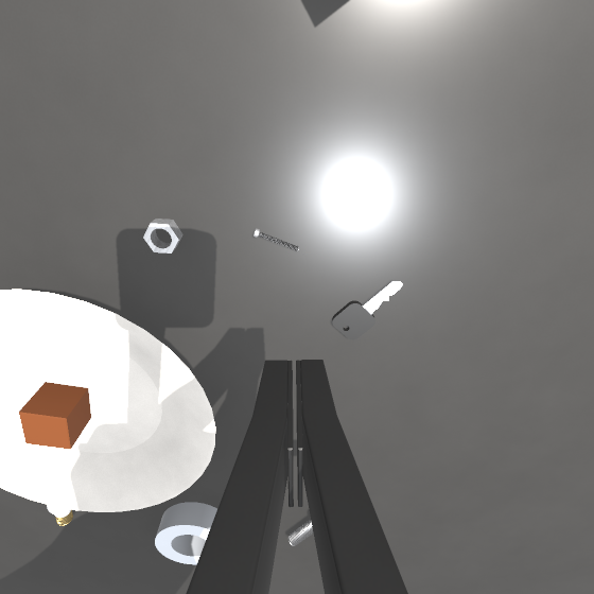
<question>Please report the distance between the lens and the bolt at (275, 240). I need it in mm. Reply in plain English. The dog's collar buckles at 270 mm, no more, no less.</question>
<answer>Measured from the camera, the bolt at (275, 240) is 200 mm away.</answer>
